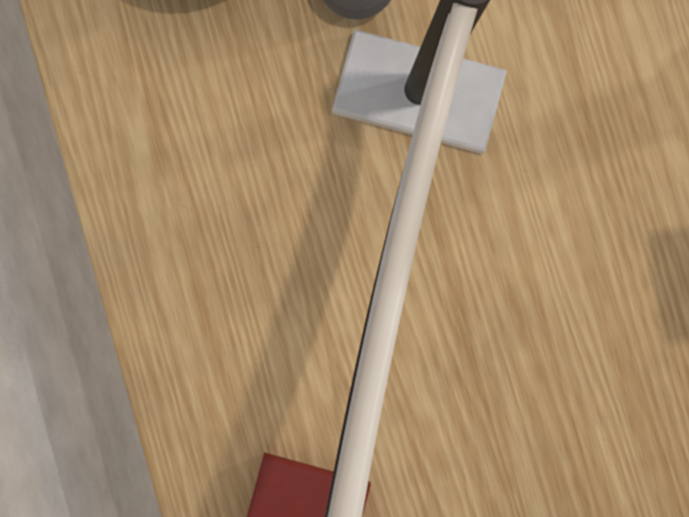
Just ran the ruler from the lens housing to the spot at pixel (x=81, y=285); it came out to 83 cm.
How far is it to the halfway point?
That would be 41.5 cm.
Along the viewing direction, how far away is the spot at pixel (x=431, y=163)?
39.7 cm from the camera.
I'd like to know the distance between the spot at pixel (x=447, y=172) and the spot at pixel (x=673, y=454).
It comes to 25.5 cm.
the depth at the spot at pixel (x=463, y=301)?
It's 61.9 cm away.
